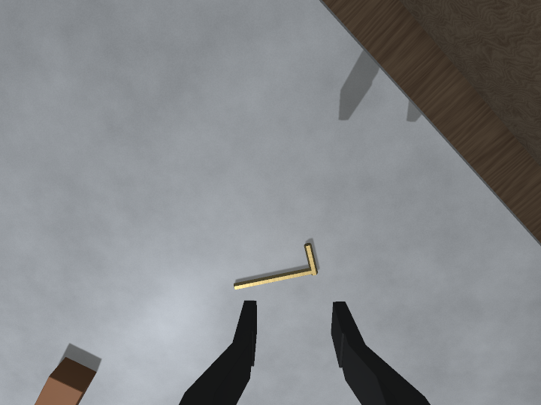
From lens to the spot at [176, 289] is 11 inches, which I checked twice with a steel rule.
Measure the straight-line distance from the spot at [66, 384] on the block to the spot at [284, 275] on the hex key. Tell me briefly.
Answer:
Straight line: 8.5 inches.
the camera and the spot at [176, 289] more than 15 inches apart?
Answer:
no
